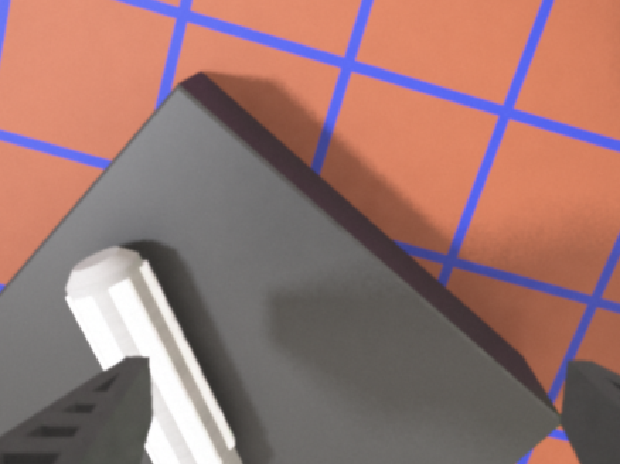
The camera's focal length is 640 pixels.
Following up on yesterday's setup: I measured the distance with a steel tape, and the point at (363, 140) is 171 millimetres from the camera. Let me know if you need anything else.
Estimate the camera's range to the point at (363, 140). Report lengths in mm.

171 millimetres

